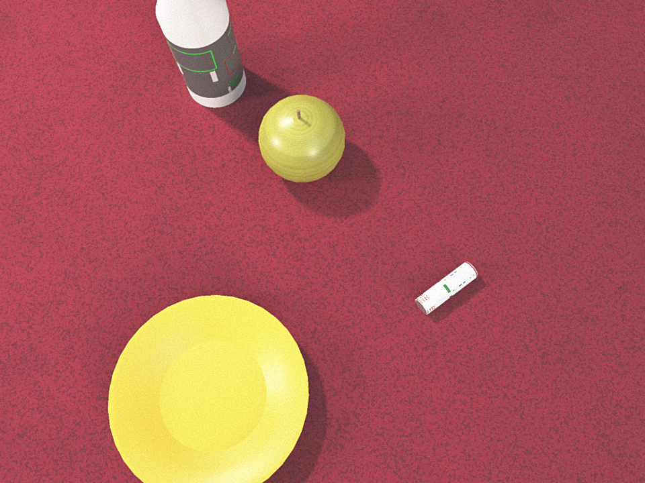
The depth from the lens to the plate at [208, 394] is 42 centimeters.
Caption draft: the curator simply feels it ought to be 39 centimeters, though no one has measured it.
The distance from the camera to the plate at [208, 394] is 42 centimeters.
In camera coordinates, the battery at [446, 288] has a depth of 43 centimeters.
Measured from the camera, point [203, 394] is 42 centimeters away.
